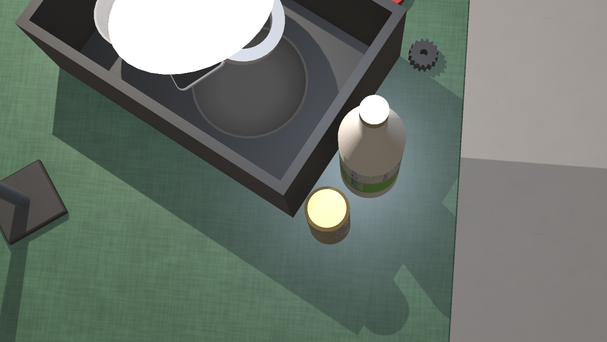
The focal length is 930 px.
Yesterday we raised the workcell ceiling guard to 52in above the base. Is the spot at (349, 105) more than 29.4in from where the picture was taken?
yep
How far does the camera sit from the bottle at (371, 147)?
Maybe 39.2in.
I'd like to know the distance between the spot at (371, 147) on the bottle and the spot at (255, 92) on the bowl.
11.5in or so.
